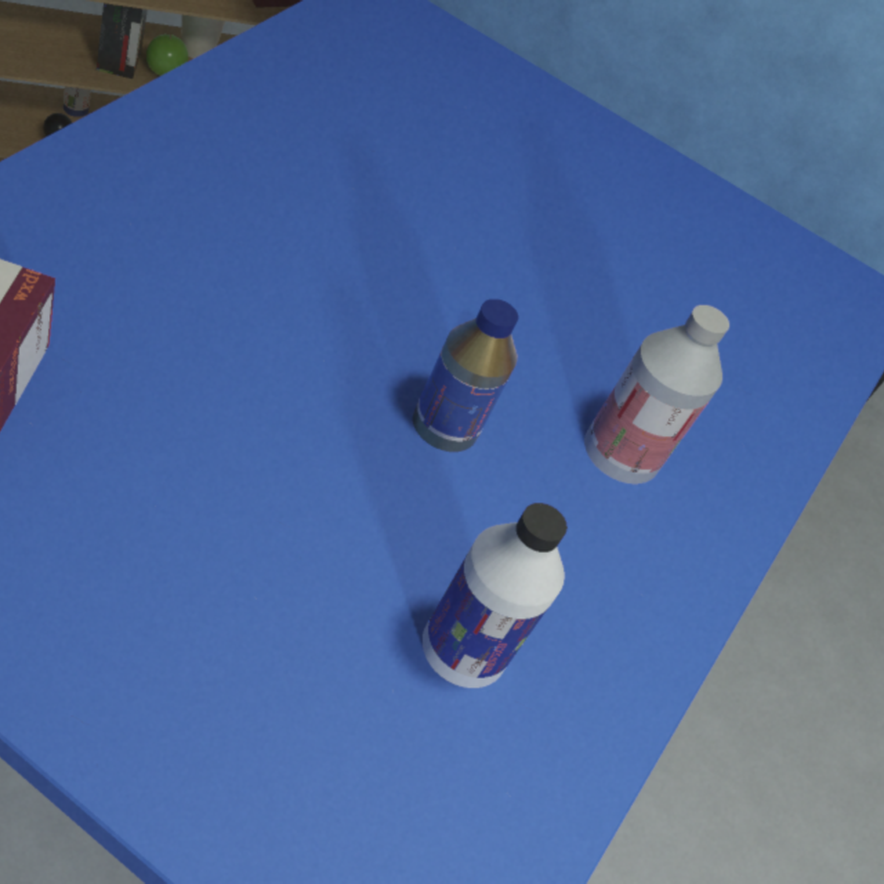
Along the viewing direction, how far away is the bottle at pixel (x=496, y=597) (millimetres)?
802 mm
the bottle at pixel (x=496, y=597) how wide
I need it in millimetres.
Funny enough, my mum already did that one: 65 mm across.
65 mm
